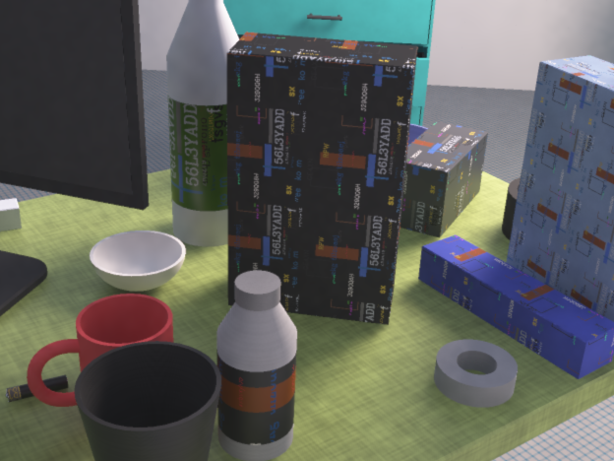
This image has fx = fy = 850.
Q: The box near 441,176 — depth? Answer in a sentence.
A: Seen from the camera, the box near 441,176 lies at a depth of 871 millimetres.
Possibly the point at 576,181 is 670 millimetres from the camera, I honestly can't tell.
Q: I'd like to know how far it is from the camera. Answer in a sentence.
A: Seen from the camera, the point at 576,181 lies at a depth of 723 millimetres.
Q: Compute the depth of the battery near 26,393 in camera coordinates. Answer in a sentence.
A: The camera is separated from the battery near 26,393 by 638 millimetres.
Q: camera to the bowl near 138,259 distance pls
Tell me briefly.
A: The camera depth at the bowl near 138,259 is 823 millimetres.
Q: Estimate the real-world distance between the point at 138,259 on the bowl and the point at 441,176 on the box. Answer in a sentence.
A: The straight-line distance between the point at 138,259 on the bowl and the point at 441,176 on the box is 316 millimetres.
